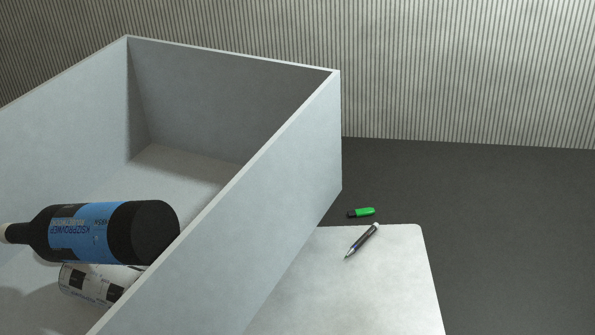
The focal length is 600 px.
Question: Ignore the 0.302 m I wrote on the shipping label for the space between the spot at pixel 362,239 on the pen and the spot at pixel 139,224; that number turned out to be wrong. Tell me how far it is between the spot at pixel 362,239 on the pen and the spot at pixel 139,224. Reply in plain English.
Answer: approx 0.353 m

